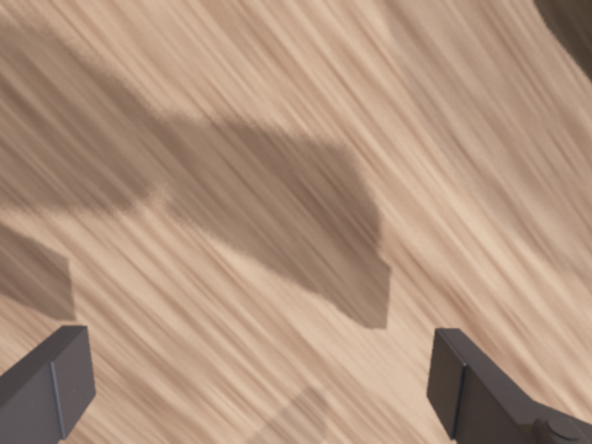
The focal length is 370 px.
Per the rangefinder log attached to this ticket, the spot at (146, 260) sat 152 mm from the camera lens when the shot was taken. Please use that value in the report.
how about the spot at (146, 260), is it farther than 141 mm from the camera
Yes
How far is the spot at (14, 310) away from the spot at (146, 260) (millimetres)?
About 64 mm
